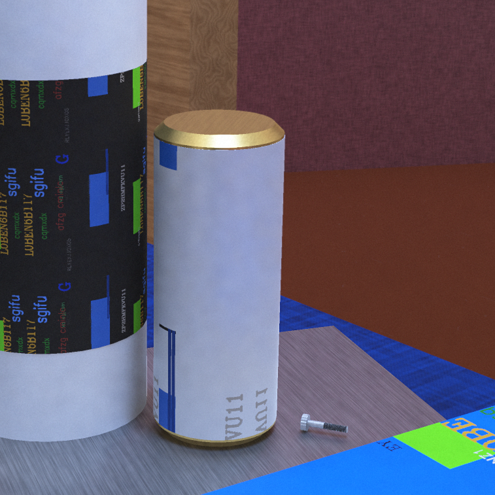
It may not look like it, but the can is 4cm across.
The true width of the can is 4cm.
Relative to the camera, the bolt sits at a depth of 46cm.
